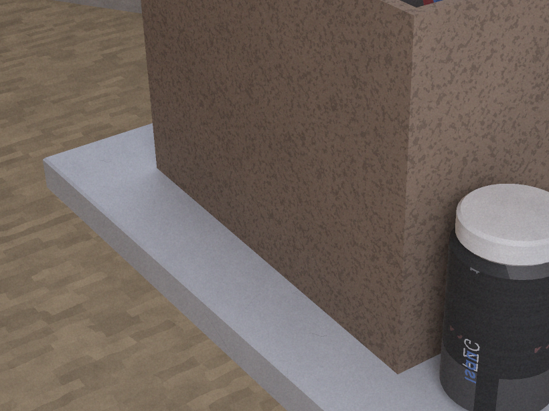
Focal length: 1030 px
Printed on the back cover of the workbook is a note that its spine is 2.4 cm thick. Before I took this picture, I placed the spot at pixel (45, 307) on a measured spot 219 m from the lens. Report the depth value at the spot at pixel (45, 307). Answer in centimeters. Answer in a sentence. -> That 219 m doesn't fit this picture. I'd estimate 219 cm.
